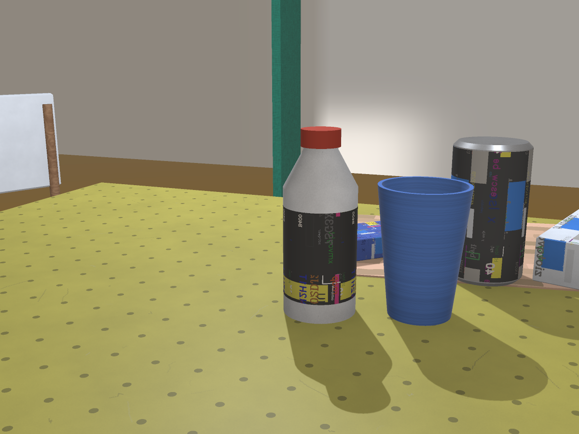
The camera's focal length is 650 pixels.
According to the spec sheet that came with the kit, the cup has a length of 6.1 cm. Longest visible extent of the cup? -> 6.1 cm.
